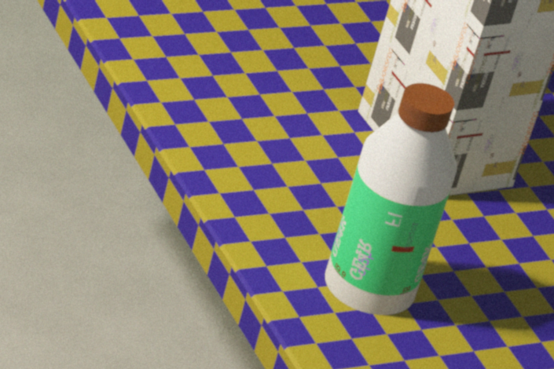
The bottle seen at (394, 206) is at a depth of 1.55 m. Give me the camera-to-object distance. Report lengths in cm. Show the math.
Distance = 155.0 cm (your figure)
There's nothing to calculate: the depth is 155.0 cm.
